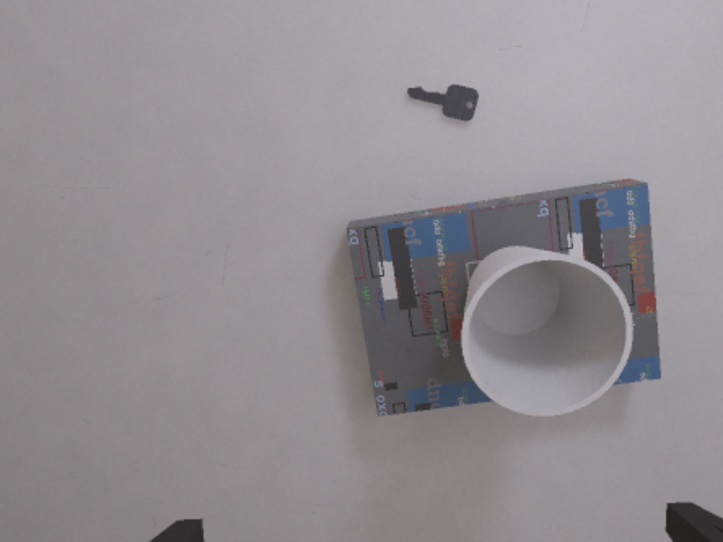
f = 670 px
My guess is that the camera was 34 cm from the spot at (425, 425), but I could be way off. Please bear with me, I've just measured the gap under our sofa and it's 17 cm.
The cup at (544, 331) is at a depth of 38.1 cm.
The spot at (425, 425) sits 44.4 cm from the camera.
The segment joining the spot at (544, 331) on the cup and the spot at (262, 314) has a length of 17.7 cm.
